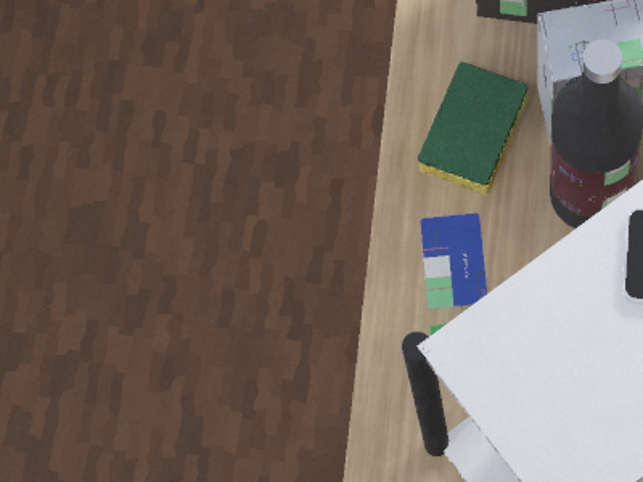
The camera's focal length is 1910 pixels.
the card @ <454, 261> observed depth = 5.6 ft
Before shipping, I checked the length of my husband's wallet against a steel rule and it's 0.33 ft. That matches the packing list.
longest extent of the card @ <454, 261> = 0.3 ft
